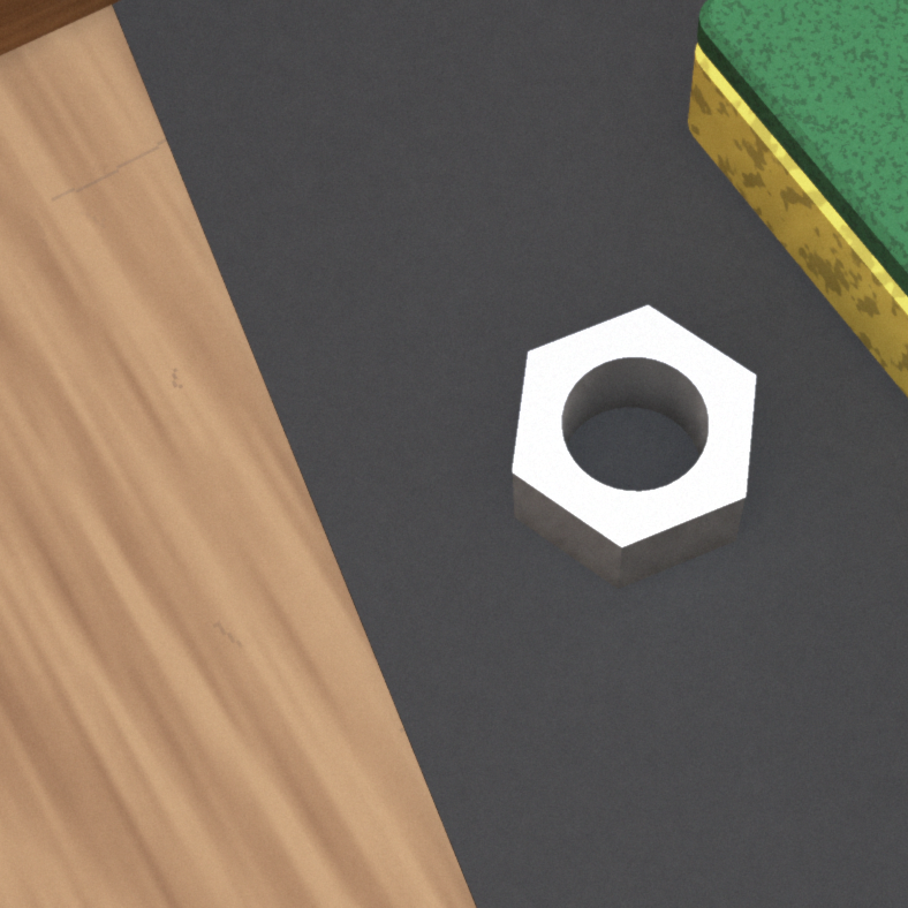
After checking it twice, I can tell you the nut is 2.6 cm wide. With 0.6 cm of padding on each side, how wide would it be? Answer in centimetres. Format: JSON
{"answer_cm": 3.8}

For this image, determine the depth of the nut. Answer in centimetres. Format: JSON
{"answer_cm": 25.1}

